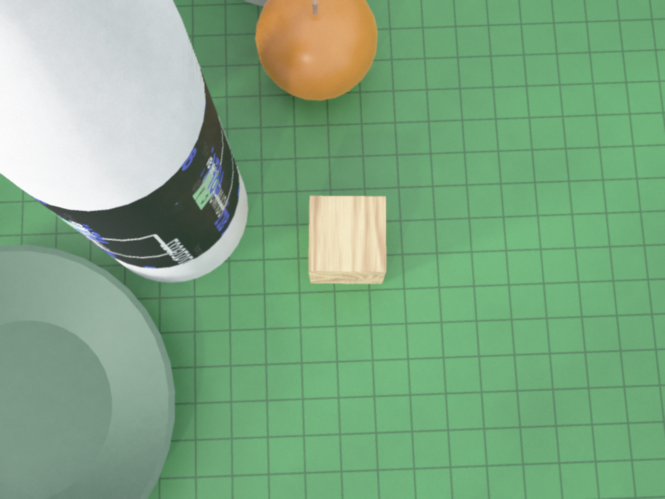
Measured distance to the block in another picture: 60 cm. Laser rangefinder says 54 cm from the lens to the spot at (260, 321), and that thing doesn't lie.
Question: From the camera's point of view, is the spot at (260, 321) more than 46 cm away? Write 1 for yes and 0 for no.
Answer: 1

